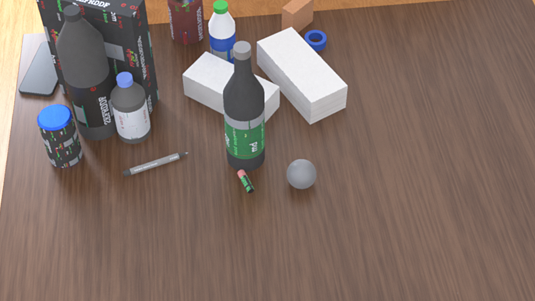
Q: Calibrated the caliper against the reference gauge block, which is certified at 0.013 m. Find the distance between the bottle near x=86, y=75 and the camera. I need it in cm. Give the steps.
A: Actual size: about 8.6 cm
Edge pixels: (64, 77), (108, 66)
Size in pixels = sqrt((108 - 64)^2 + (77 - 66)^2) = 45 px
Focal length: about 810 px
Depth = focal length * actual size / size in pixels = 810 * 8.6 / 45 = 154.8 cm
